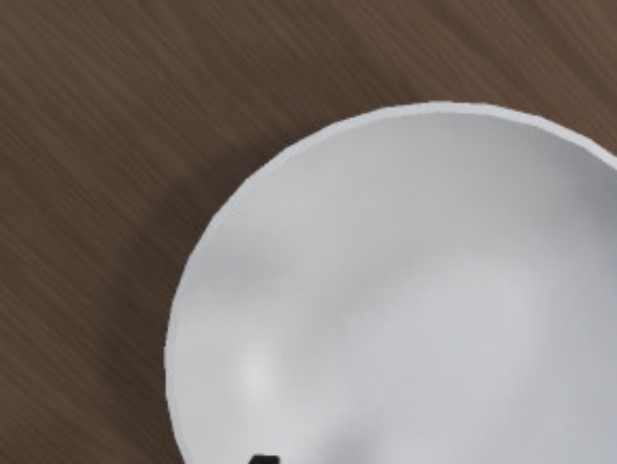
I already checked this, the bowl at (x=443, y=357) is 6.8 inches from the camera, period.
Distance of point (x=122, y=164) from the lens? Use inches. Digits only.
7.3
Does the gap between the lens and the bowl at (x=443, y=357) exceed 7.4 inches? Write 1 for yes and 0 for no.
0
